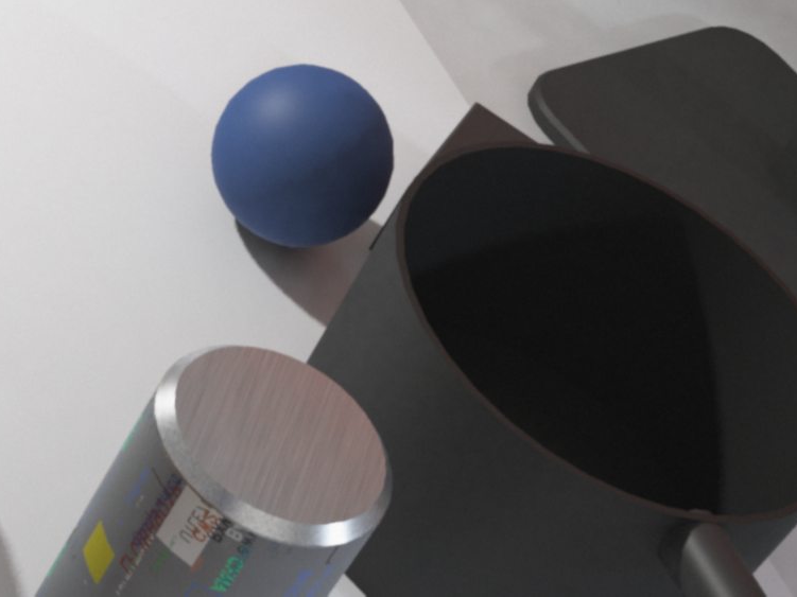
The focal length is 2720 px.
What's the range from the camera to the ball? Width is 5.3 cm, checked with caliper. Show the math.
Actual size = 5.3 cm (given)
Edges: (211, 155), (393, 155)
Size in the image = 393 - 211 = 182 px
Distance from the camera = focal length × actual size / size in the image = 2720 × 5.3 / 182 = 79.2 cm
